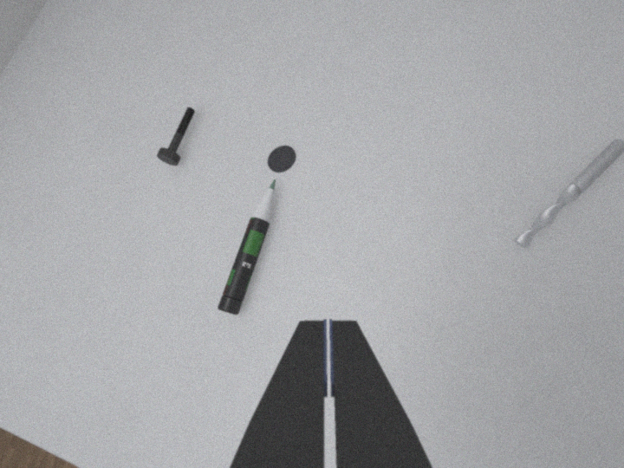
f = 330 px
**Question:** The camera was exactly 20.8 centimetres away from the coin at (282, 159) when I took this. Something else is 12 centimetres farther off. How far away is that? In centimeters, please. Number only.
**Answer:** 32.8

